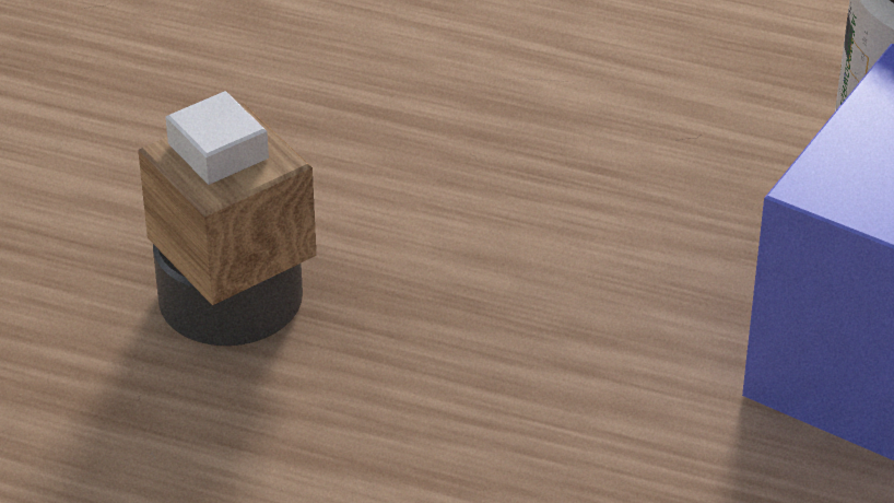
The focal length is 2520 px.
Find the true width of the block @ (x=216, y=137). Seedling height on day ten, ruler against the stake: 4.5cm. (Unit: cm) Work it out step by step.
Distance ≈ 76.0 cm
Opposite edges: (179, 154), (256, 120)
Apparent span = √((256 − 179)² + (154 − 120)²) = 84 px
Actual span = distance × apparent span ÷ focal length = 76.0 × 84 ÷ 2520 = 2.5 cm
